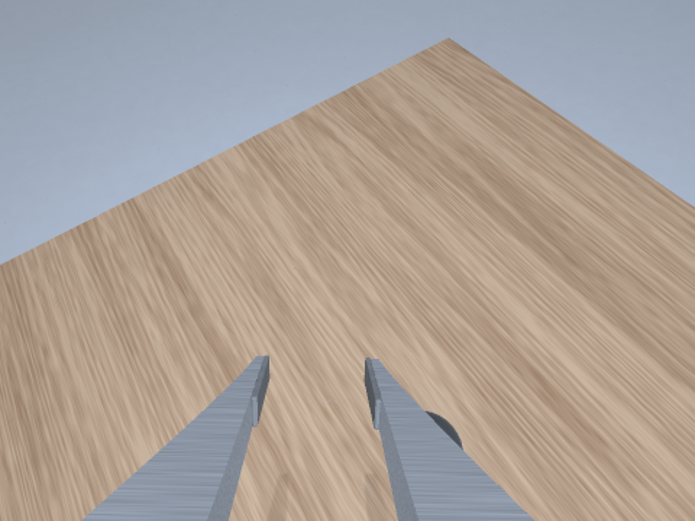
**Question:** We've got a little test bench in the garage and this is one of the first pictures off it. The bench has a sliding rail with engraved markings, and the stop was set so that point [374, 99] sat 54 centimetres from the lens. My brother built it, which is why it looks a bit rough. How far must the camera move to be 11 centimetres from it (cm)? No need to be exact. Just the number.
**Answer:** 43

